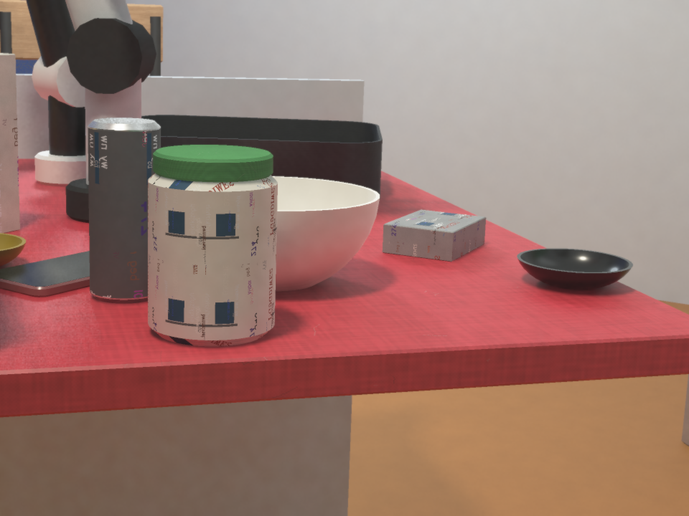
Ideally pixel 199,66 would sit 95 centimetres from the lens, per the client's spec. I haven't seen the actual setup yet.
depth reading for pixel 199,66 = 427.7 centimetres.
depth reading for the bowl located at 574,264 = 100.2 centimetres.
